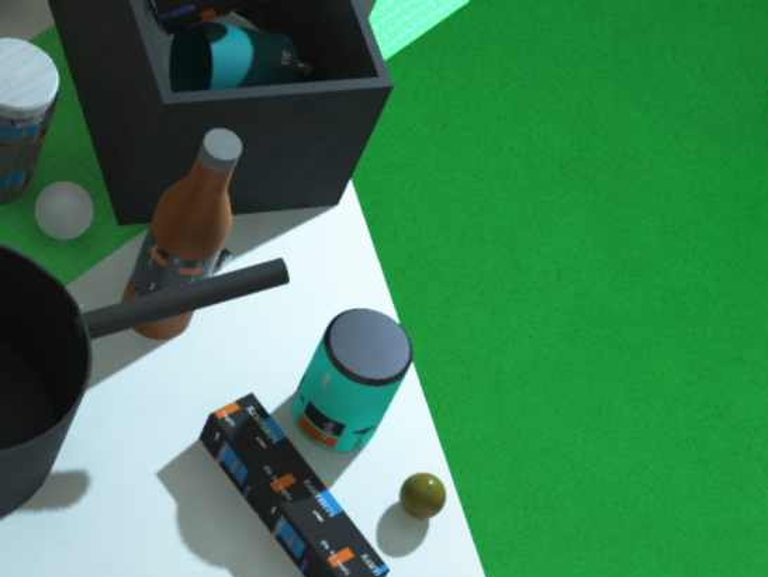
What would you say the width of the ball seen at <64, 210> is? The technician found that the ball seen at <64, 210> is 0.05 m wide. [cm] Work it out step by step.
Actual span ≈ 5.0 cm (your figure)
So the width is 5.0 cm.
